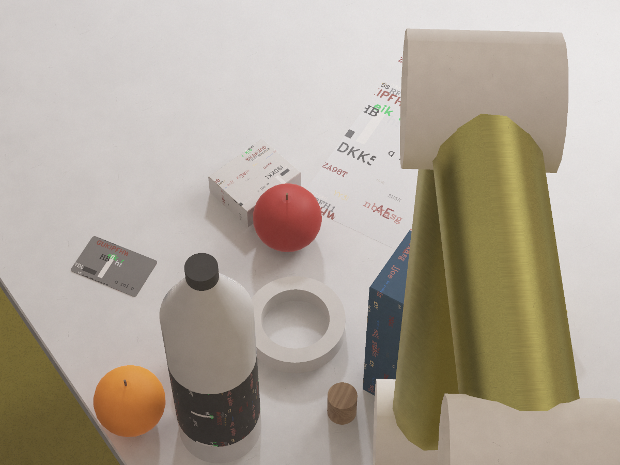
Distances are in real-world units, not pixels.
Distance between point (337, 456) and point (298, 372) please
0.11 m.
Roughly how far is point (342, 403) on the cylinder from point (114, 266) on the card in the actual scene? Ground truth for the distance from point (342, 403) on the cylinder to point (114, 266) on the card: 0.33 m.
0.33 m.
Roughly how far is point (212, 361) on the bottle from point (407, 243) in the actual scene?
0.23 m.
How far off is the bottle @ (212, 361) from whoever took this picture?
1.28 m.
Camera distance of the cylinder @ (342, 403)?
1.46 m.
